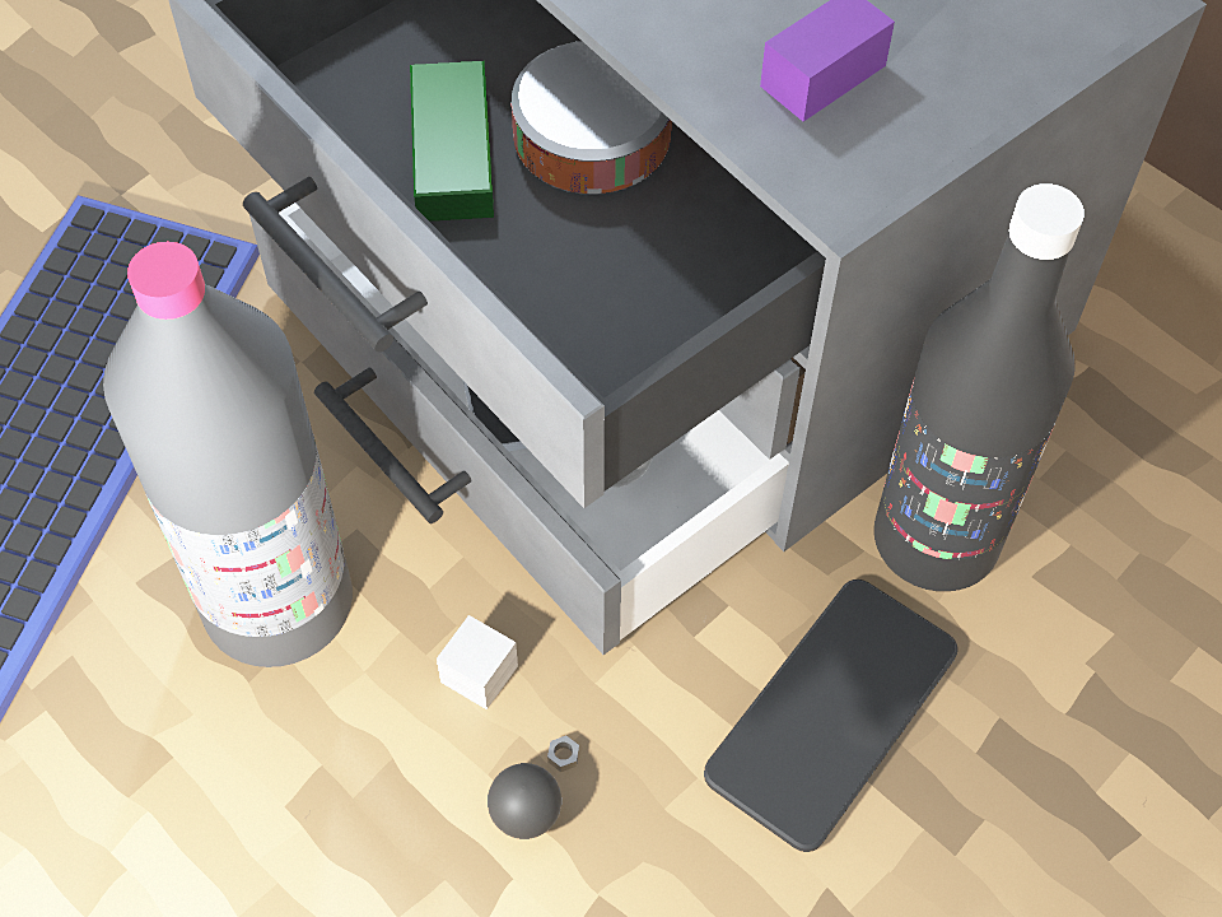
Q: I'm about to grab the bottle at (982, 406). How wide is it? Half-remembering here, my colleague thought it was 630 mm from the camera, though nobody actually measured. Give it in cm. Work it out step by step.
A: Depth ~ 86.6 cm
Edge pixels: (921, 358), (1057, 414)
Span in pixels = sqrt((1057 - 921)**2 + (414 - 358)**2) = 147 px
Focal length ~ 1730 px
True span = depth * span in pixels / focal length = 86.6 * 147 / 1730 = 7.4 cm
